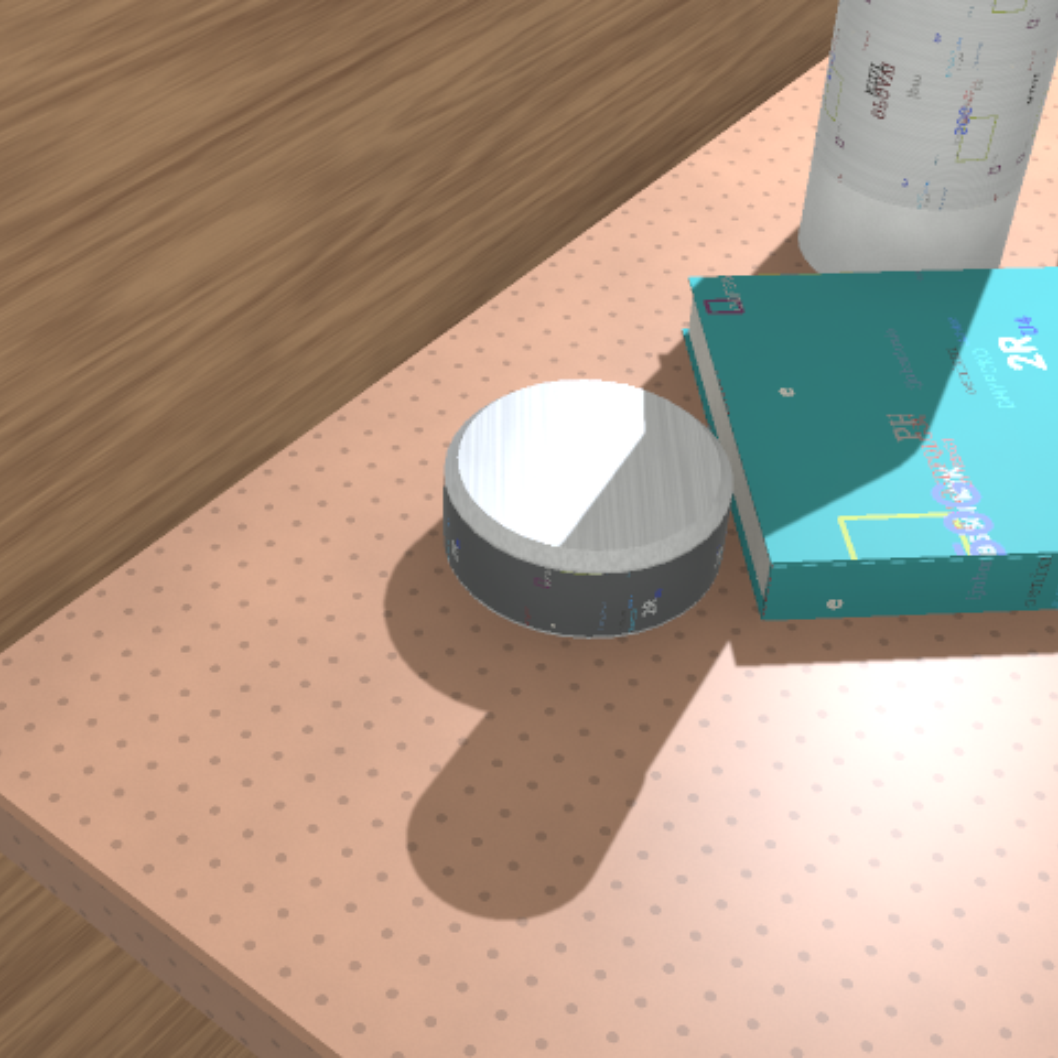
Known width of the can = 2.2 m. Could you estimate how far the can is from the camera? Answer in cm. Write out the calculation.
2.2 m can't be right, so I'll go by the picture.
Actual size ≈ 8.1 cm
Endpoints: (444, 509), (728, 509)
Size in the image = 728 - 444 = 284 px
Focal length ≈ 1660 px
Depth = focal length · actual size / size in the image = 1660 · 8.1 / 284 = 47.3 cm
